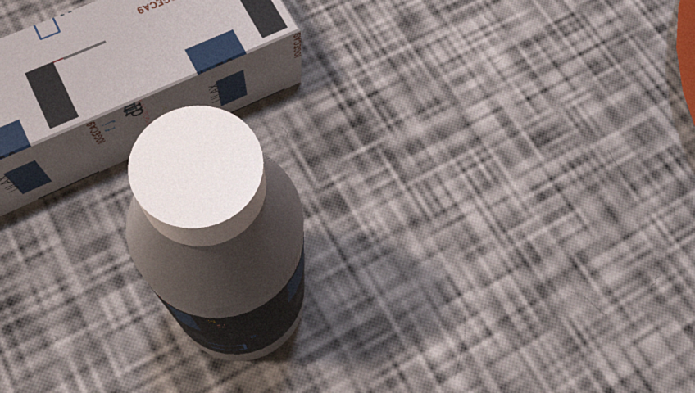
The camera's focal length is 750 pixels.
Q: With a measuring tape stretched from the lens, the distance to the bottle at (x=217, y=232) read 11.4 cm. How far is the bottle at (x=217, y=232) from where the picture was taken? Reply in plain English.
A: Measured from the camera, the bottle at (x=217, y=232) is 11.4 cm away.
